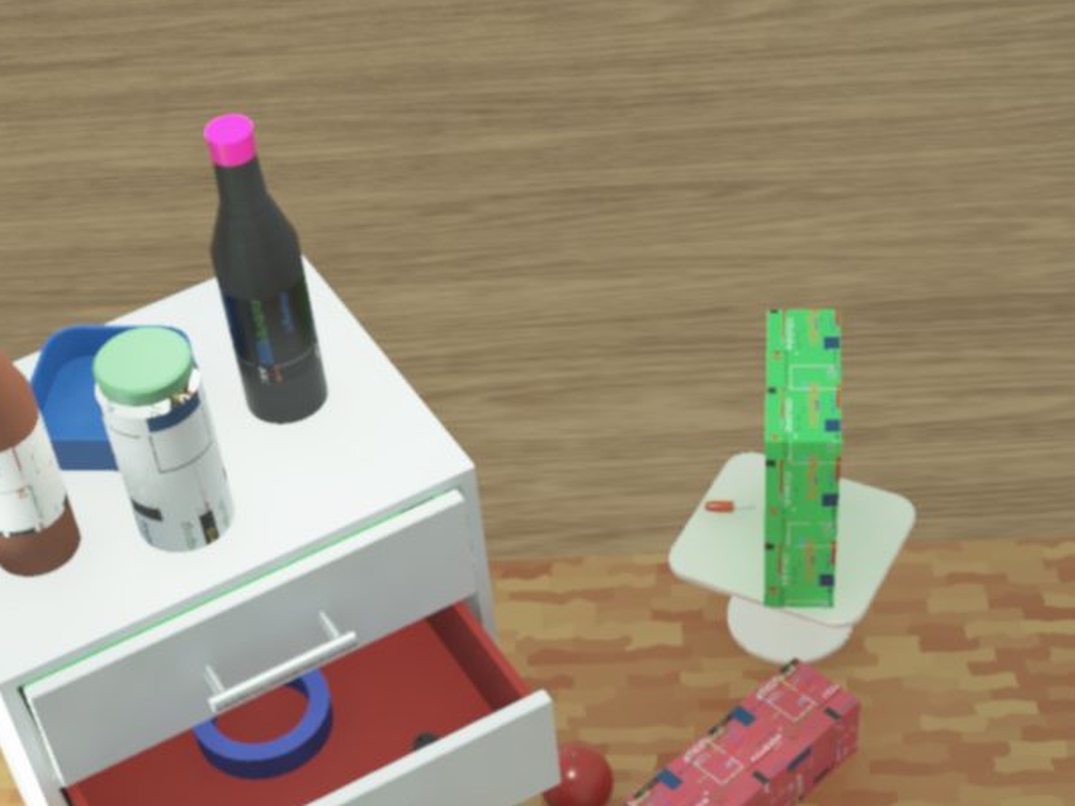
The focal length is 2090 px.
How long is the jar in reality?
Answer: 0.5 ft.
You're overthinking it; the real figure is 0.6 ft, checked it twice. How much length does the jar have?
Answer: 0.6 ft.
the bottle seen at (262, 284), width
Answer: 0.2 ft.
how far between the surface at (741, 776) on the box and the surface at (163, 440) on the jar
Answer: 2.4 ft.
